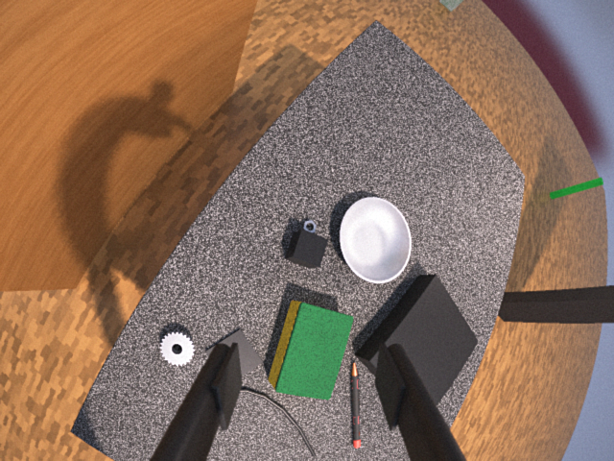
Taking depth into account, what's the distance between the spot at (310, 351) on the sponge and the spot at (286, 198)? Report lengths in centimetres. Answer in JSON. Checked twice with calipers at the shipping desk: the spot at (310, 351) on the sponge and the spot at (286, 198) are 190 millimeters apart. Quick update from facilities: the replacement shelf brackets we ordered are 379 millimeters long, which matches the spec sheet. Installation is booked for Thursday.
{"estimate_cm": 19}
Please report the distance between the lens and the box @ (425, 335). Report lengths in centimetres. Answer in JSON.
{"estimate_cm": 36.6}
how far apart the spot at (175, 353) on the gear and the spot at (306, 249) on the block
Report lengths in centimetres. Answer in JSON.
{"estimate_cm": 19.2}
